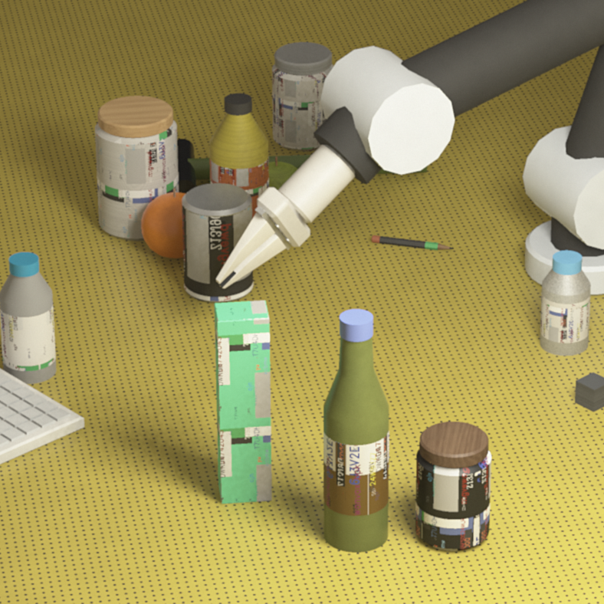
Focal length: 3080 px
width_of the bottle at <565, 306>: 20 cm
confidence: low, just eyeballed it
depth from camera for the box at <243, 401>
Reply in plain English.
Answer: The distance between the lens and the box at <243, 401> is 287 cm.
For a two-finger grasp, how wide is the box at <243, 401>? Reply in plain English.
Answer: The span of the box at <243, 401> from edge to edge is 5 cm.
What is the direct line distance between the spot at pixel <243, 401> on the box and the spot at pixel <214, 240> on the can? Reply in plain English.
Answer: The direct distance between the spot at pixel <243, 401> on the box and the spot at pixel <214, 240> on the can works out to 40 cm.
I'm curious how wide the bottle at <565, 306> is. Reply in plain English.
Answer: The bottle at <565, 306> measures 5 cm across.
